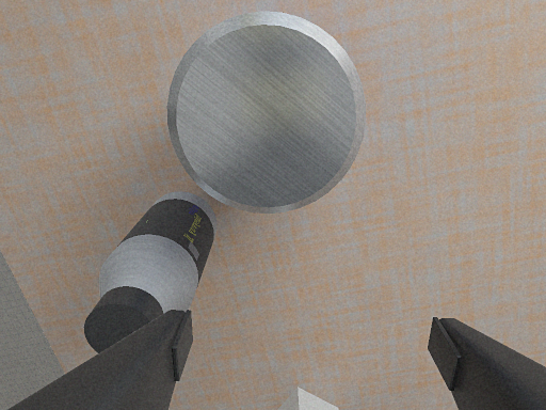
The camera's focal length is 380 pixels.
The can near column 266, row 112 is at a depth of 12.2 centimetres.
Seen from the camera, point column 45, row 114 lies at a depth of 24.3 centimetres.
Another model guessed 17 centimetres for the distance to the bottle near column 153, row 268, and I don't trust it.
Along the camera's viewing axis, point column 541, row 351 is 30.6 centimetres out.
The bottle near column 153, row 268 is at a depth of 17.8 centimetres.
